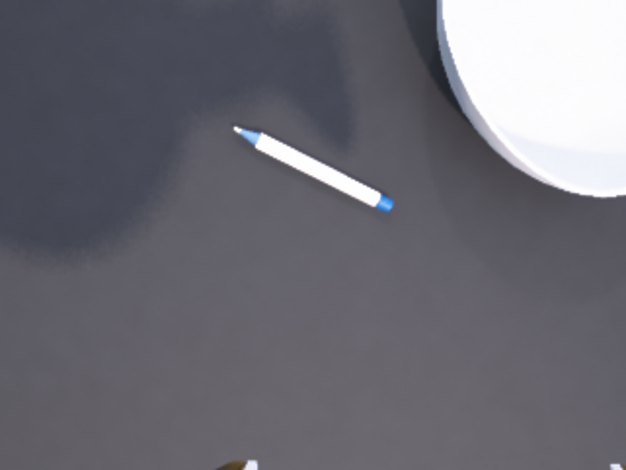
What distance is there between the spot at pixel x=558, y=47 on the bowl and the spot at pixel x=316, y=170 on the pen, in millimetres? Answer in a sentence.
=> The vector from the spot at pixel x=558, y=47 on the bowl to the spot at pixel x=316, y=170 on the pen has a length of 207 mm.
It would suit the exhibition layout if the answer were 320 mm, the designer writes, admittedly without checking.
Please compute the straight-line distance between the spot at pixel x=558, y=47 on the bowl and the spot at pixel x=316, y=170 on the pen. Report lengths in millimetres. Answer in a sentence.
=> Going straight from the spot at pixel x=558, y=47 on the bowl to the spot at pixel x=316, y=170 on the pen covers 207 mm.
